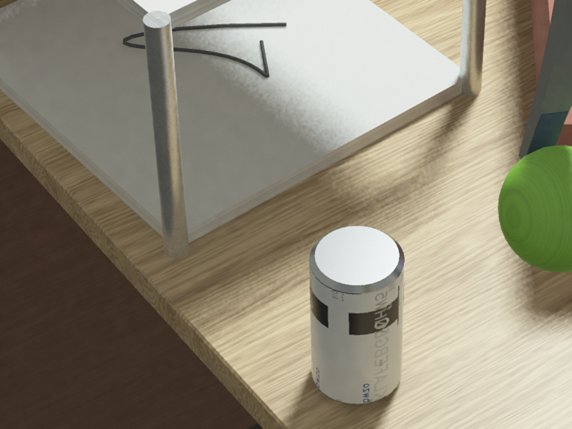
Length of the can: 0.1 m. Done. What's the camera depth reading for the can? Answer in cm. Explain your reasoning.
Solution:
True size = 10.0 cm (given)
Edge pixels: (356, 226), (356, 404)
Size in pixels = 404 − 226 = 178 px
Focal length ≈ 2040 px
Depth = focal length × true size / size in pixels = 2040 × 10.0 / 178 = 114.6 cm
